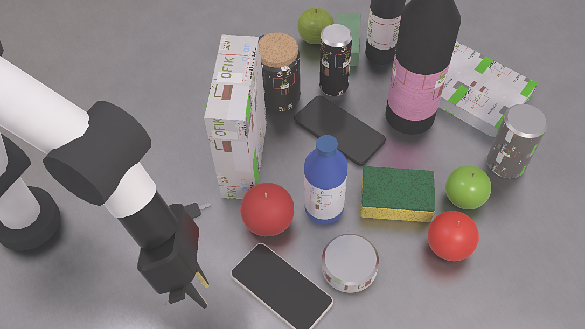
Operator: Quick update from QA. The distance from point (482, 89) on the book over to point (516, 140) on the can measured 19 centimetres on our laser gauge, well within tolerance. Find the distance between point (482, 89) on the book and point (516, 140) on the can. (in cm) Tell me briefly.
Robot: The stated value is 19 centimetres.
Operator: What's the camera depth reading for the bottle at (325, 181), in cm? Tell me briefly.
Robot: It's 94 centimetres away.
